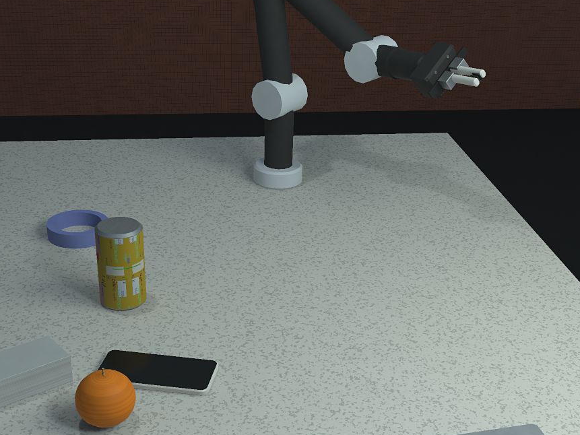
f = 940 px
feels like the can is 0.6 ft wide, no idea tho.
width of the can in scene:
0.2 ft
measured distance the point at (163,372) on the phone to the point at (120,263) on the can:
0.6 ft
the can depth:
4.3 ft
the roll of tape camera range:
5.2 ft
